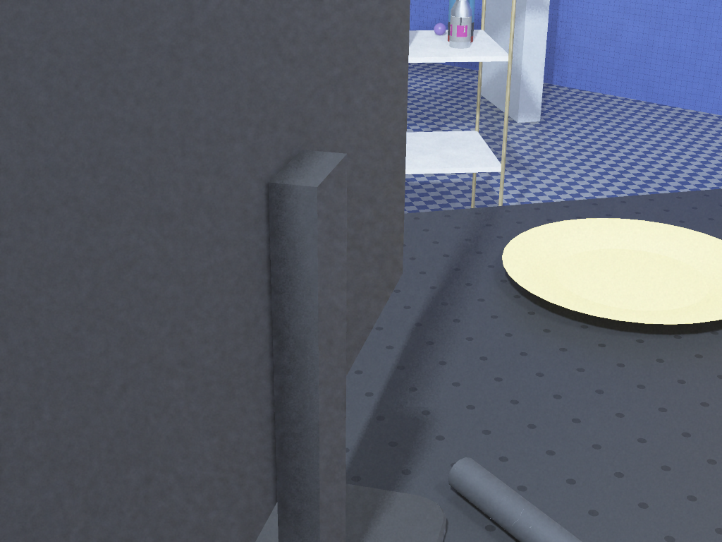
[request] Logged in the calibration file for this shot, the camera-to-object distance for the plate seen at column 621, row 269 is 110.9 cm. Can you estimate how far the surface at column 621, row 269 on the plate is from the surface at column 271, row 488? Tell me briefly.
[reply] 62.4 cm
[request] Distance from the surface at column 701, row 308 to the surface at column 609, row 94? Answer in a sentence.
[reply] I get 358 cm.
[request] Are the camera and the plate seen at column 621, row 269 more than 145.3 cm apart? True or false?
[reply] False
